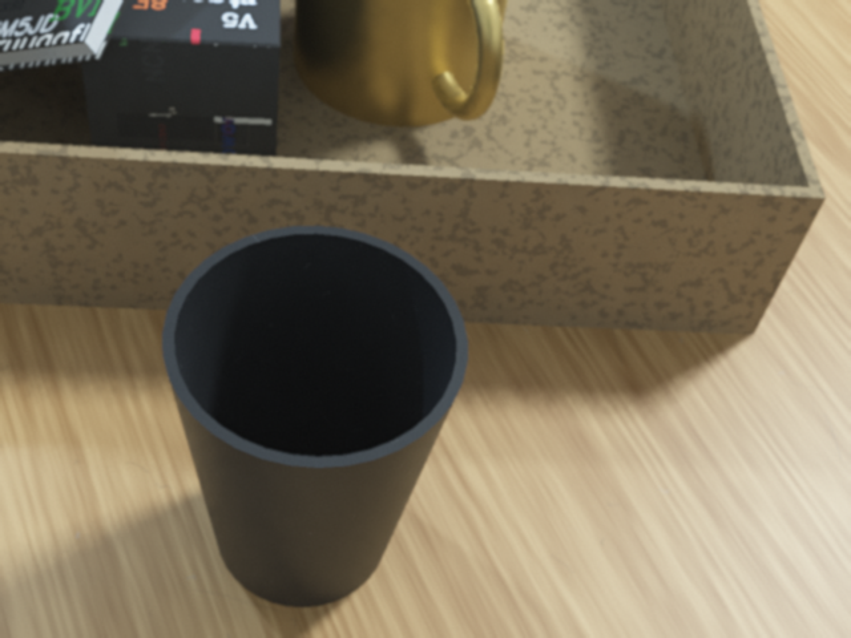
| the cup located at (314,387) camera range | 0.38 m |
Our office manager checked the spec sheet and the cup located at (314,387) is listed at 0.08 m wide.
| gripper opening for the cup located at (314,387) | 0.08 m |
